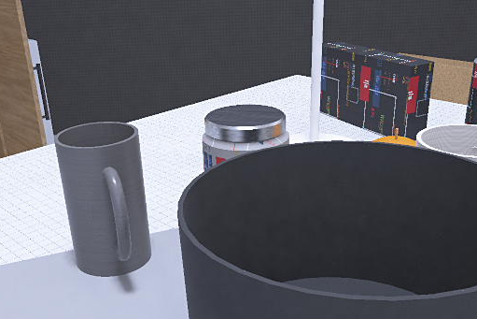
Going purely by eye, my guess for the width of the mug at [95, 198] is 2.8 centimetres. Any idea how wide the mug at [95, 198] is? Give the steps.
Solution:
Depth ≈ 46.7 cm
Opposite edges: (66, 205), (143, 192)
Size in pixels = √((143 - 66)² + (205 - 192)²) = 78 px
Focal length ≈ 580 px
Real size = depth · size in pixels / focal length = 46.7 · 78 / 580 = 6.3 cm
